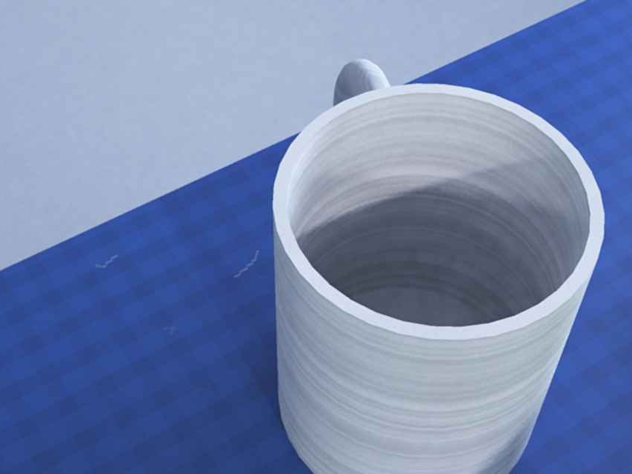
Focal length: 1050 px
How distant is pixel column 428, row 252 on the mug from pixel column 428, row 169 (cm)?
3.6 cm.
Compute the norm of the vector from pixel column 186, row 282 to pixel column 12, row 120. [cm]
118.1 cm.
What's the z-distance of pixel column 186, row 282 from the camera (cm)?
32.2 cm.
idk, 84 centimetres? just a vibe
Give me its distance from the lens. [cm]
32.2 cm.
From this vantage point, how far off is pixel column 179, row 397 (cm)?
29.8 cm.
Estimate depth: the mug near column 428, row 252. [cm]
30.2 cm.
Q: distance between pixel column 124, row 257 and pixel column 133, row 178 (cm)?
105.9 cm.
